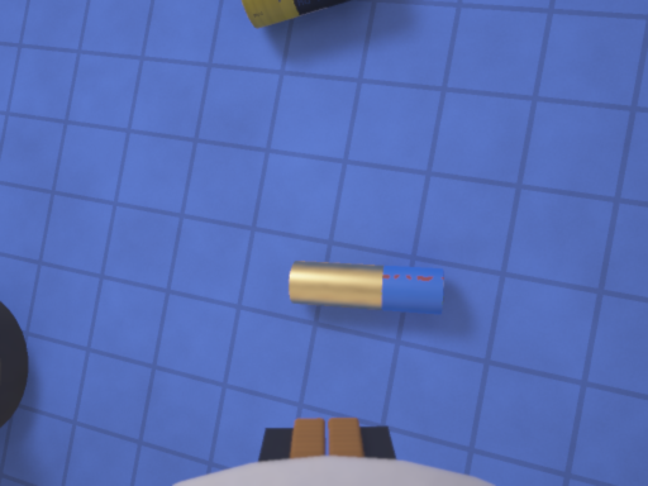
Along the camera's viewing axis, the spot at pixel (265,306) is 0.22 m out.
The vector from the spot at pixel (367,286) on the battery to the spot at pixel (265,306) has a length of 0.06 m.
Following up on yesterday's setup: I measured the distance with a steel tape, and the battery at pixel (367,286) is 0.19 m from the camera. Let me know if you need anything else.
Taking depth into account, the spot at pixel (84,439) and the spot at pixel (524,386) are 0.23 m apart.
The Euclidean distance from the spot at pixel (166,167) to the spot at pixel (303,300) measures 0.11 m.
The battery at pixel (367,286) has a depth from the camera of 0.19 m.
